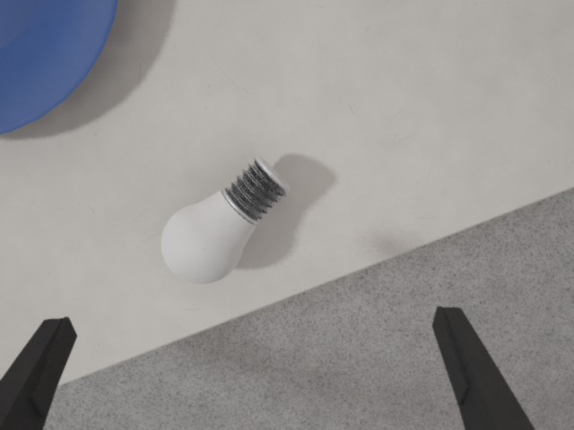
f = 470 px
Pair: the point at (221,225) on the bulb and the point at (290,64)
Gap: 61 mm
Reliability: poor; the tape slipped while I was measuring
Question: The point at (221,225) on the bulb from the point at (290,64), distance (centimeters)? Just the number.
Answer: 9.2

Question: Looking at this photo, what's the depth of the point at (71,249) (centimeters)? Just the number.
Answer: 26.3

